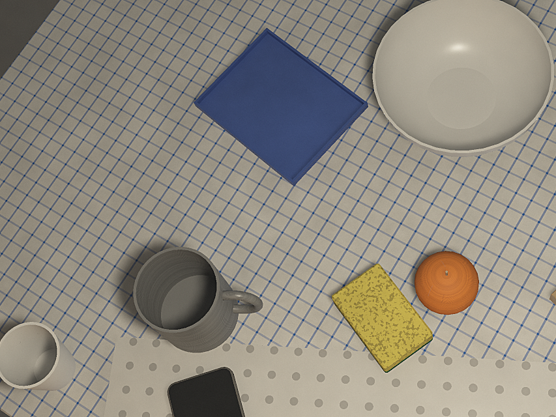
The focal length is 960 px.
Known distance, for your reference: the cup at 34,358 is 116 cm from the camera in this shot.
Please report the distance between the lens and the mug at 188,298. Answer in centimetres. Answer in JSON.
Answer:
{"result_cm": 116.2}
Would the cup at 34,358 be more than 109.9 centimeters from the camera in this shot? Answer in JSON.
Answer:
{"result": true}
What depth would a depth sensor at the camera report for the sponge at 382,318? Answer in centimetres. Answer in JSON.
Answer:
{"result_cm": 108.8}
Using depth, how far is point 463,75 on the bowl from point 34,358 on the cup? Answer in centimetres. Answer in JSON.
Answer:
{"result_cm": 63.5}
